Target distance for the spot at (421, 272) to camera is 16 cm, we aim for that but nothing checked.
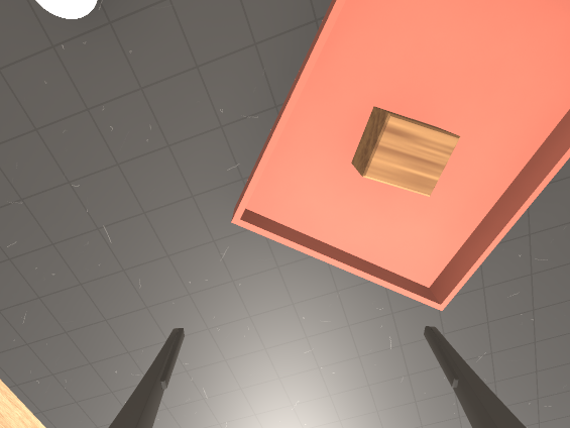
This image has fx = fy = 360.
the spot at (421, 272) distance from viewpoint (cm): 30
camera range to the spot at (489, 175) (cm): 27
